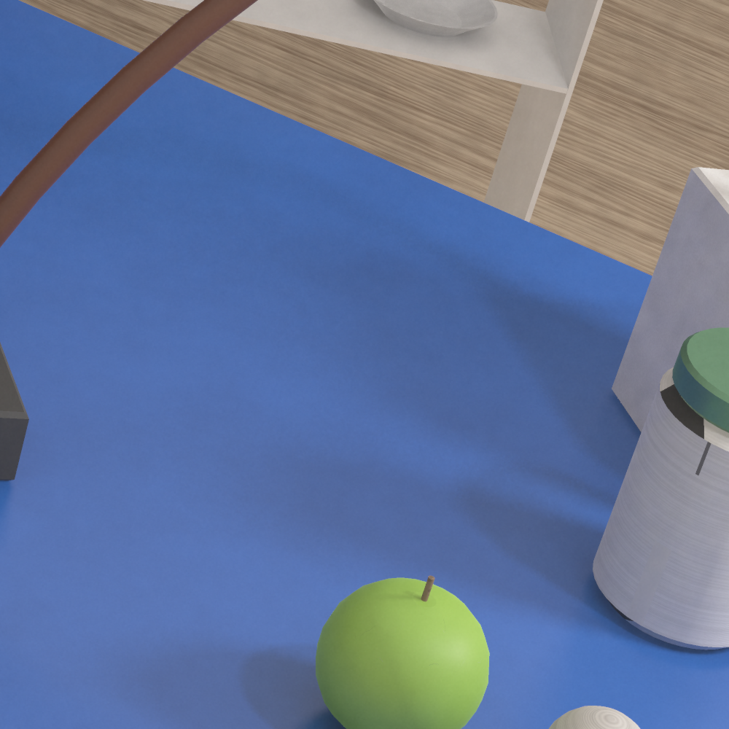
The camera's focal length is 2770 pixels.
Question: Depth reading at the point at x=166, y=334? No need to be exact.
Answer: Roughly 126 centimeters.

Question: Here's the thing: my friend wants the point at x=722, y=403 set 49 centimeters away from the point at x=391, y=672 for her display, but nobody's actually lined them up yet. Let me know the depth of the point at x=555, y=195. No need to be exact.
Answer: 332 centimeters, roughly.

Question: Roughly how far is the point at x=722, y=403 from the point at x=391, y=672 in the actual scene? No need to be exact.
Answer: The distance is about 19 centimeters.

